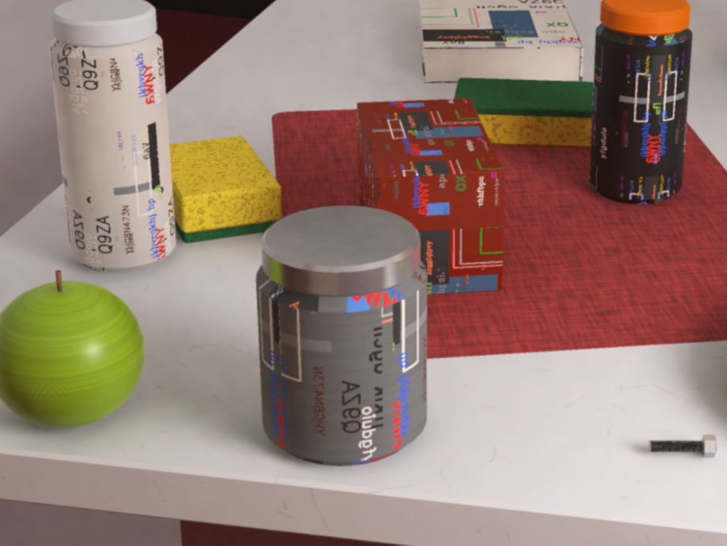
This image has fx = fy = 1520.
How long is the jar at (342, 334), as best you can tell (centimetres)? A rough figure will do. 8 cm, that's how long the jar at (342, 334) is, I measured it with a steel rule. 8
